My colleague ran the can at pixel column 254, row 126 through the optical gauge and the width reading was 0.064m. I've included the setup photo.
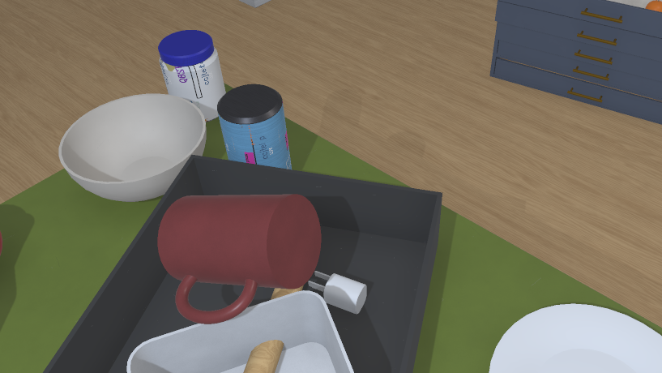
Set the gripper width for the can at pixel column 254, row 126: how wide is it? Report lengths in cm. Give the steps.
Actual size = 6.4 cm (as stated)
No estimate is needed, so the answer is 6.4 cm.
